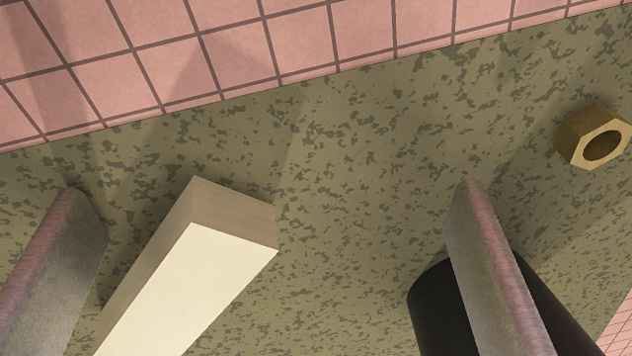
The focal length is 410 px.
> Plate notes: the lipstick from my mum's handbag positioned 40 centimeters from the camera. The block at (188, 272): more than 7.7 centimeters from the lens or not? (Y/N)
Y
